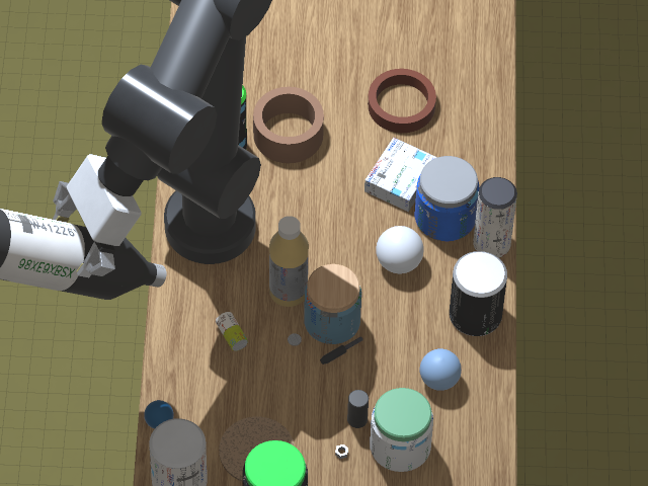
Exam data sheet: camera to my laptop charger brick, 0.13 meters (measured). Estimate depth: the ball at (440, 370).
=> 3.97 meters
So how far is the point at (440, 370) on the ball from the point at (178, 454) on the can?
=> 0.39 meters
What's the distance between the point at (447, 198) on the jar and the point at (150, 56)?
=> 1.34 meters
